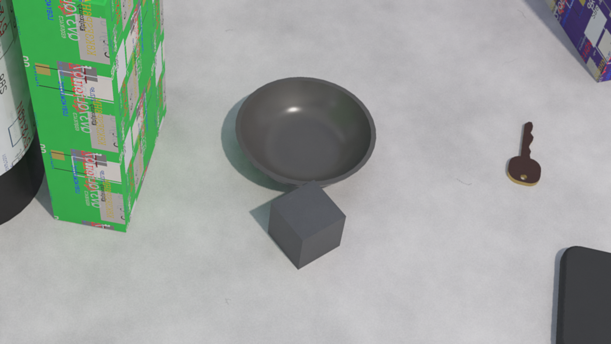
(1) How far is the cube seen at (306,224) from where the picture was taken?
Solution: It's about 20.5 inches away.
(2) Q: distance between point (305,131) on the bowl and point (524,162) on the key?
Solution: Close to 5.3 inches.
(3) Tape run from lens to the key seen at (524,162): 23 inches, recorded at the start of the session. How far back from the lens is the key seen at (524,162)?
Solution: 23 inches, as you mentioned.
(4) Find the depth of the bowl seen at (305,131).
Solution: The depth is 22.9 inches.
